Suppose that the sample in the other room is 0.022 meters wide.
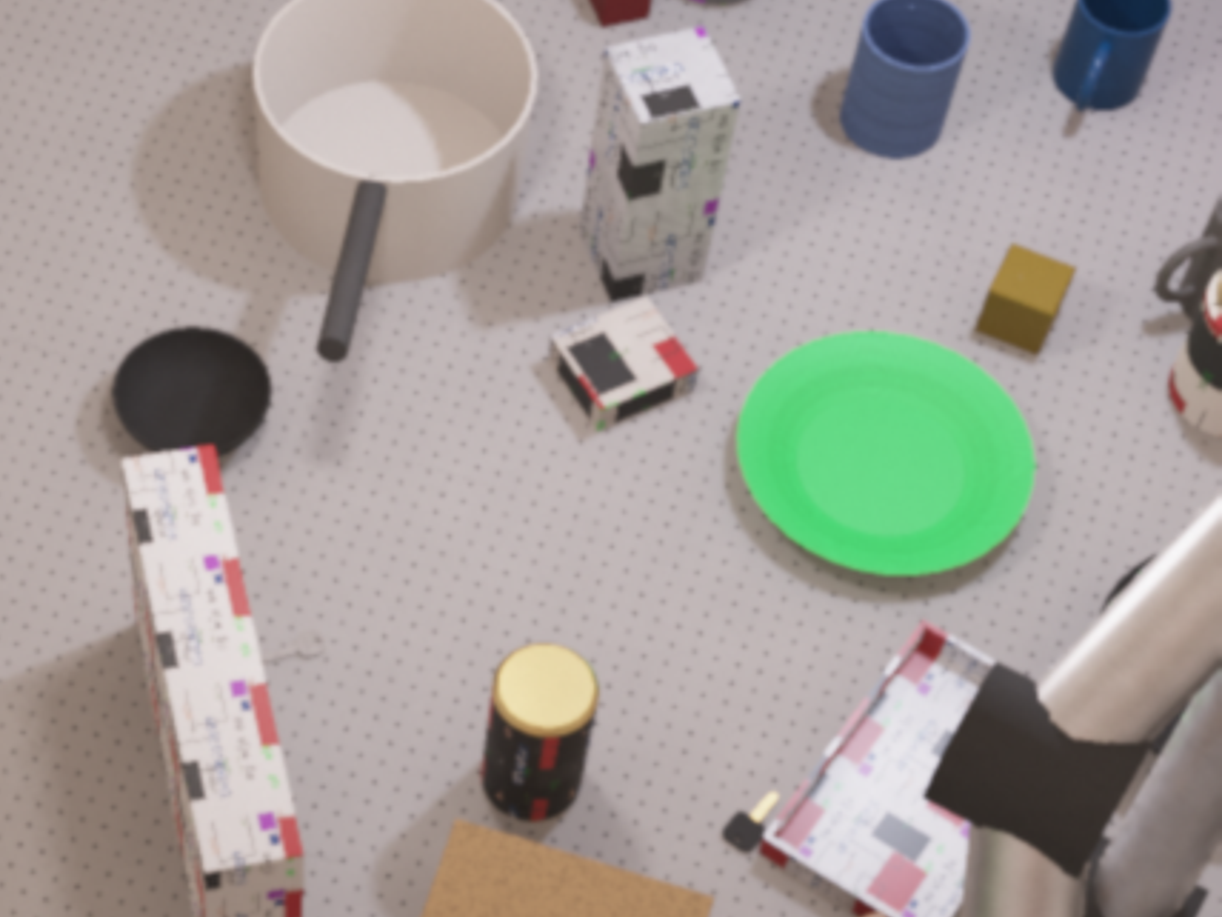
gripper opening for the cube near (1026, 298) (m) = 0.05
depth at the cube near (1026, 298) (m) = 1.93
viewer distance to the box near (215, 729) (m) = 1.59
